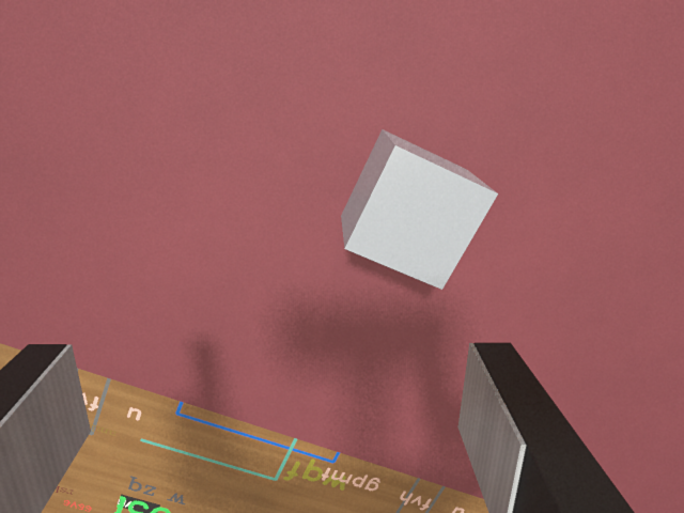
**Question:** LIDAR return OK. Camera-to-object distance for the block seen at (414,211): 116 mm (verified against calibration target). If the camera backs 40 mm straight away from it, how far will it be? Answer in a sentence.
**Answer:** It works out to 156 mm.

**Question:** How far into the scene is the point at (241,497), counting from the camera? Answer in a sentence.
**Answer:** That's 185 mm.

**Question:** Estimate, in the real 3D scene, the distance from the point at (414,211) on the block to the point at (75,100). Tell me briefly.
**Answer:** Straight line: 93 mm.

